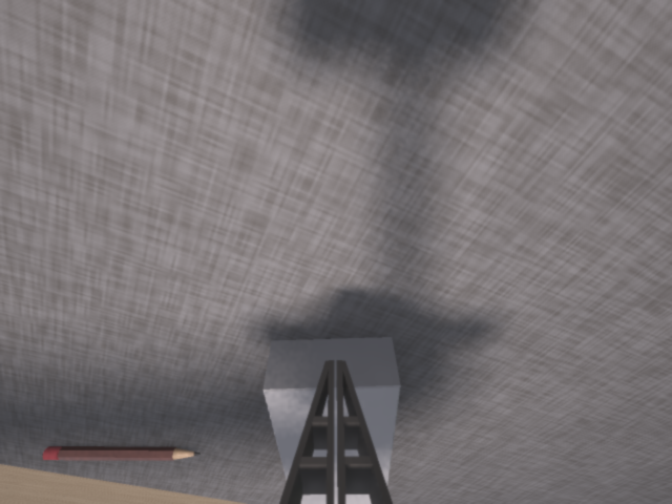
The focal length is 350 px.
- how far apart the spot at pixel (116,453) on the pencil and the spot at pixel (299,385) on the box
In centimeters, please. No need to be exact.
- about 20 centimetres
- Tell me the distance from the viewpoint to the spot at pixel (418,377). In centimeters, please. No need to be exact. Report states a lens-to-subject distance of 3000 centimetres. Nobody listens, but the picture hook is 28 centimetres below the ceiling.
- That 3000 centimetres doesn't fit this picture. I'd estimate 24 centimetres.
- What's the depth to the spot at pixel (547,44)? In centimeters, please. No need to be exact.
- about 12 centimetres
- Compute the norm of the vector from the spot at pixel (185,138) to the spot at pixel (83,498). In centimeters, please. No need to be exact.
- about 245 centimetres
